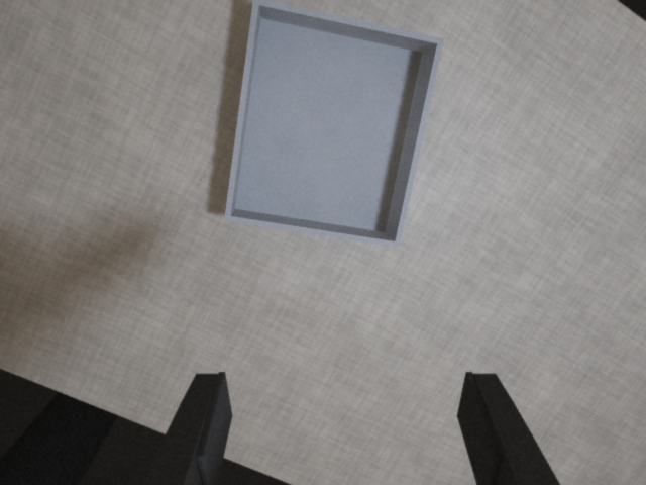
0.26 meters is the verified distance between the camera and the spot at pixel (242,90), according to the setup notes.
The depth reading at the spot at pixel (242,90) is 0.26 meters.
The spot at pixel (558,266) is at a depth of 0.34 meters.
